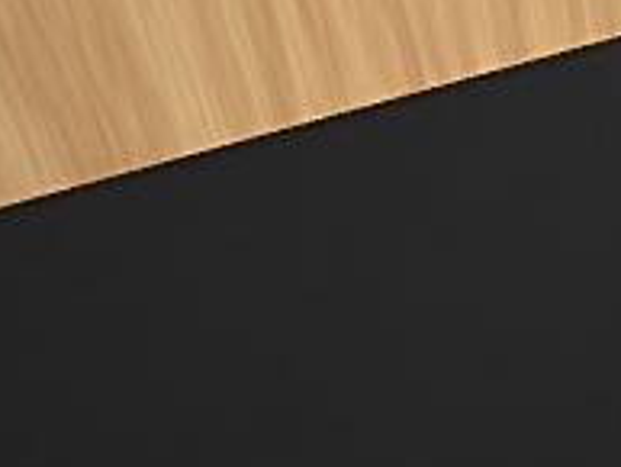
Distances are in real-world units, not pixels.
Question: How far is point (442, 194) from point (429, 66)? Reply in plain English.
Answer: I get 110.1 cm.

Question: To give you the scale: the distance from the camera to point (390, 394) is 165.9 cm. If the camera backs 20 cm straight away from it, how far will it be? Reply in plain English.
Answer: That would be 185.9 cm.

